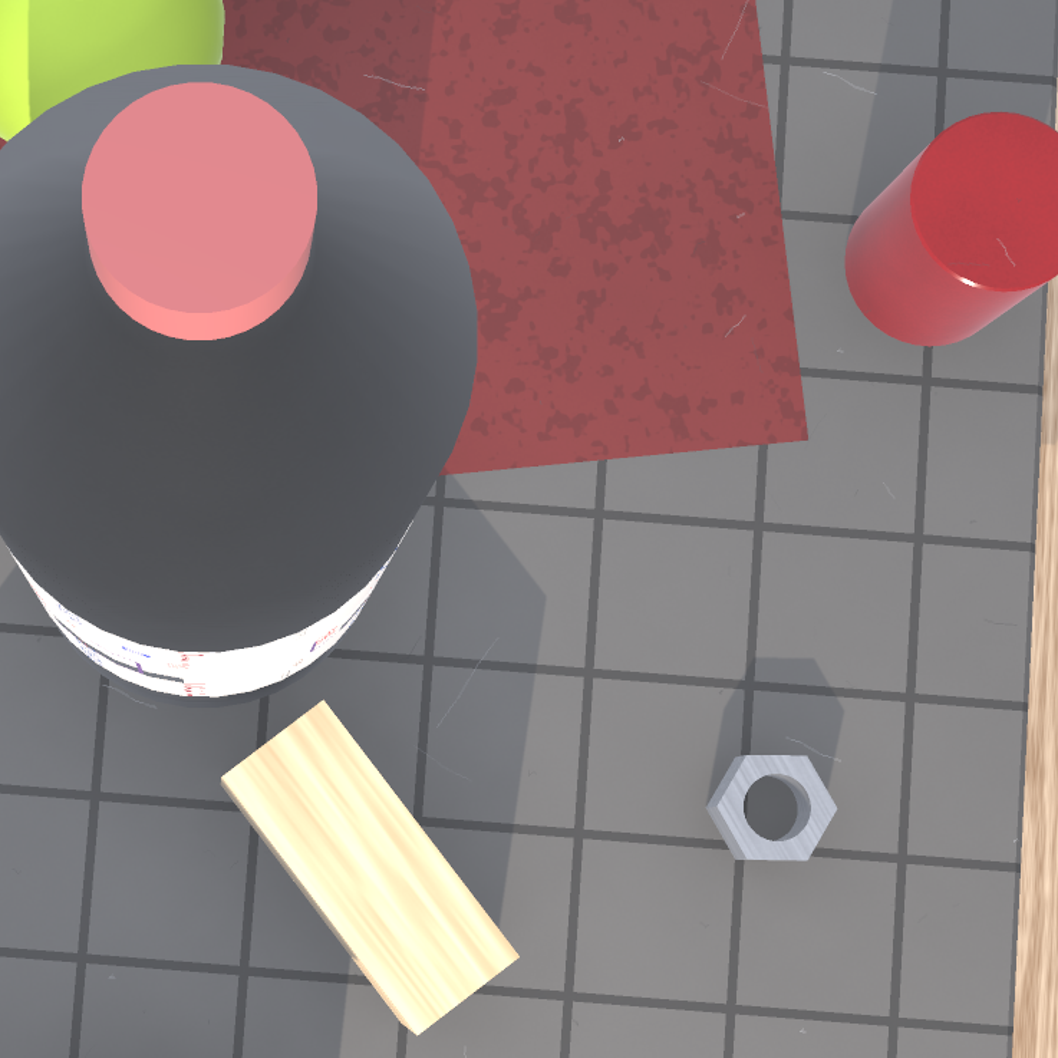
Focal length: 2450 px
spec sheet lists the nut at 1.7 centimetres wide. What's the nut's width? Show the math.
Real span = 1.7 cm (as stated)
There's nothing to calculate: the width is 1.7 cm.
